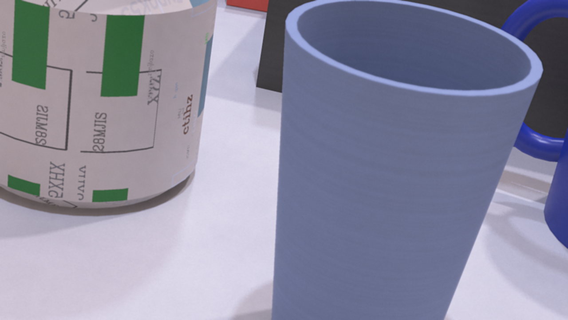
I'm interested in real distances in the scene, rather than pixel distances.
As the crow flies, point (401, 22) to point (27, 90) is 12.7 cm.
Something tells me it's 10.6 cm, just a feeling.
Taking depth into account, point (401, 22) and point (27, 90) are 12.7 cm apart.
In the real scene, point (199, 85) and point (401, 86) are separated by 14.2 cm, point to point.
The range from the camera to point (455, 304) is 36.4 cm.
